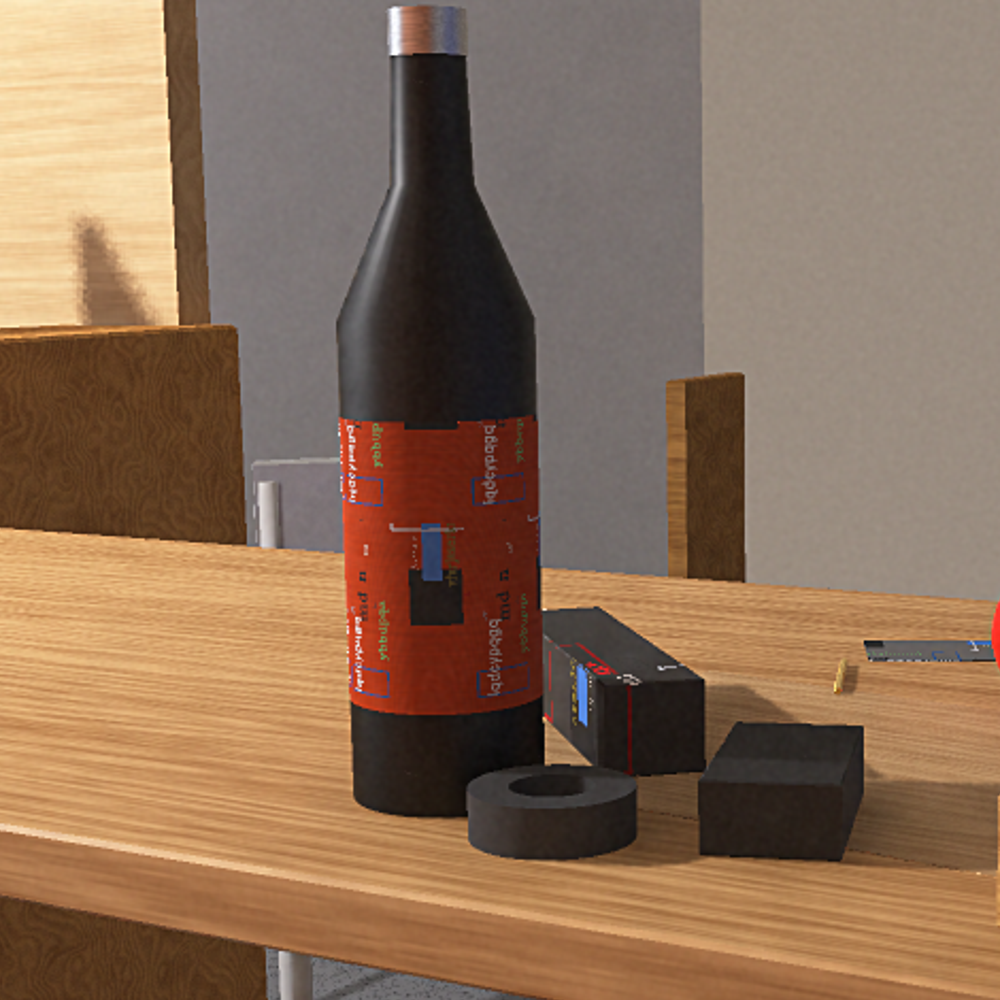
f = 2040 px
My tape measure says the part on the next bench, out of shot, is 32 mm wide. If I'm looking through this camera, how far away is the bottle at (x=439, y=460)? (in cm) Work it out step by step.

True size ≈ 7.4 cm
Edges: (338, 414), (536, 409)
Apparent size = √((536 - 338)² + (414 - 409)²) = 198 px
Distance from the camera = focal length × true size / apparent size = 2040 × 7.4 / 198 = 76.2 cm
